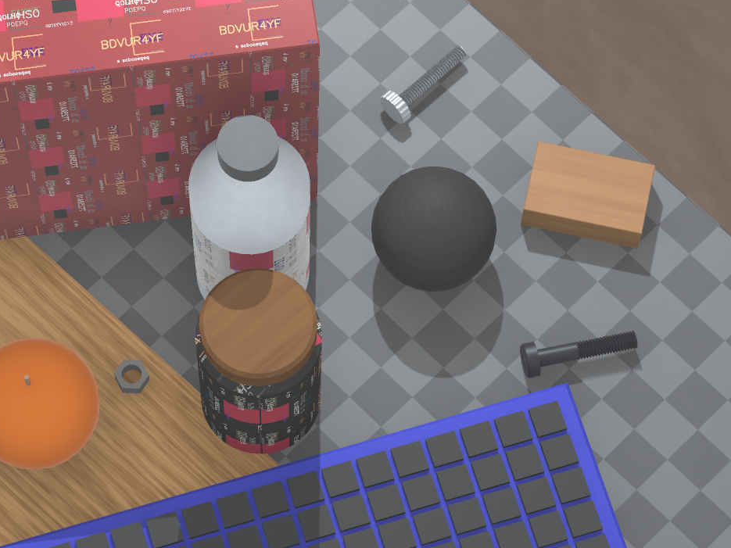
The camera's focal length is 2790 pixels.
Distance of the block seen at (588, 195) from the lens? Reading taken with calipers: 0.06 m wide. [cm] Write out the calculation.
Actual span ≈ 6.0 cm (your figure)
Edge pixels: (529, 183), (647, 207)
Span in pixels = √((647 - 529)² + (207 - 183)²) = 120 px
Depth = focal length · actual span / span in pixels = 2790 · 6.0 / 120 = 139.5 cm
